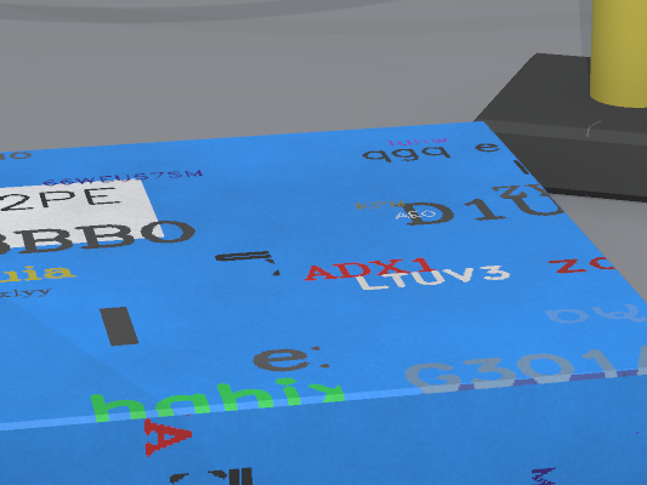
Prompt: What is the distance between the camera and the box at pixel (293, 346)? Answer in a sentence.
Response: It's about 383 mm away.

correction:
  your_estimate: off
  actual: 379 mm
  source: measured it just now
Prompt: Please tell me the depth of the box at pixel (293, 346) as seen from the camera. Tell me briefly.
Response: 379 mm, going by the figure you gave.

